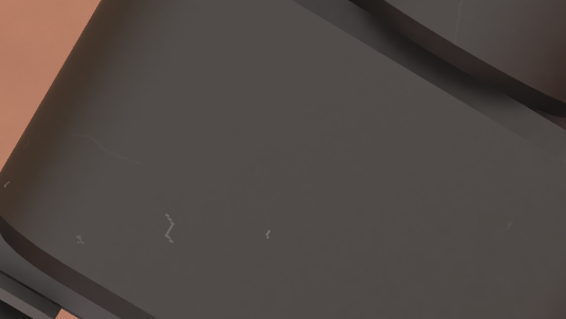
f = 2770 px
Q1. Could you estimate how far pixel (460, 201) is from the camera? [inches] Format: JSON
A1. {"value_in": 15.5}

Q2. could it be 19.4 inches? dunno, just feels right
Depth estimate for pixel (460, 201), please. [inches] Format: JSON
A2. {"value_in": 15.5}

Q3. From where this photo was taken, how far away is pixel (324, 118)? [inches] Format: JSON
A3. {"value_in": 15.5}

